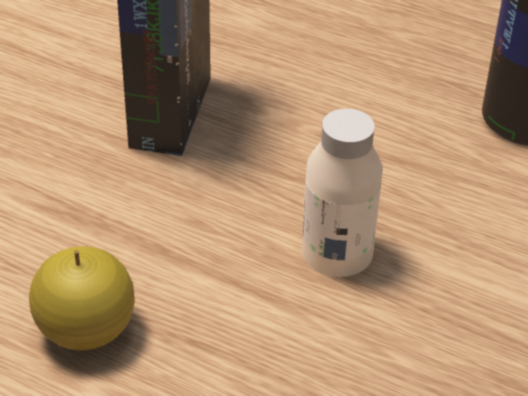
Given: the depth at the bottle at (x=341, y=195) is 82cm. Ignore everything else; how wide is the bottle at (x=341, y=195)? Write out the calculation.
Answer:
Distance ≈ 82.0 cm, as given
Edges: (305, 189), (379, 196)
Span in the image = √((379 - 305)² + (196 - 189)²) = 74 px
Focal length ≈ 1210 px
Real span = distance · span in the image / focal length = 82.0 · 74 / 1210 = 5.0 cm
